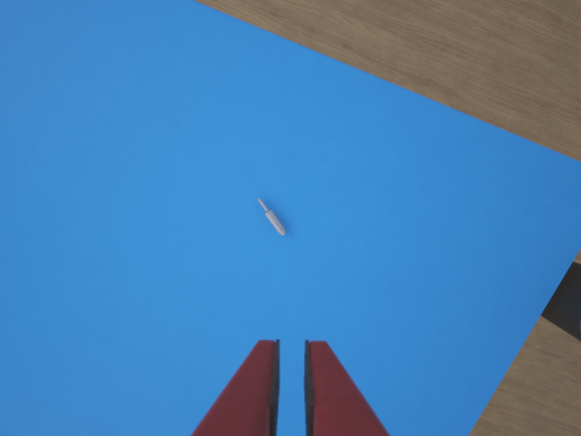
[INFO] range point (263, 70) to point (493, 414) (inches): 64.4
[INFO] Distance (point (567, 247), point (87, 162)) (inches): 22.2
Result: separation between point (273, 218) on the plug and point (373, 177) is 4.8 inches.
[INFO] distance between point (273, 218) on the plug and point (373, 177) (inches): 4.8
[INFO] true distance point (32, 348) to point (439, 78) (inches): 48
